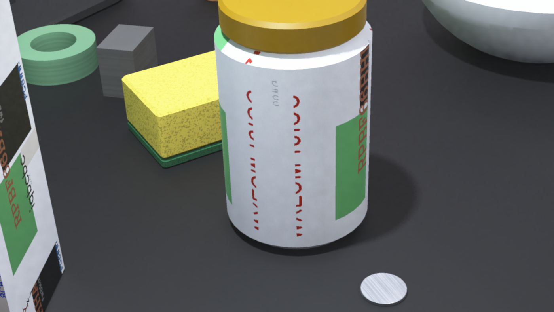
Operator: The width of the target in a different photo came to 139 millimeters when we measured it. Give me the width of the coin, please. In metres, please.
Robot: 0.022 m
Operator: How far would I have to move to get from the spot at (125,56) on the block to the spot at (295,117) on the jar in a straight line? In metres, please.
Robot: 0.206 m
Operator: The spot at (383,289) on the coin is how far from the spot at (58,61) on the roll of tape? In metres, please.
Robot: 0.297 m
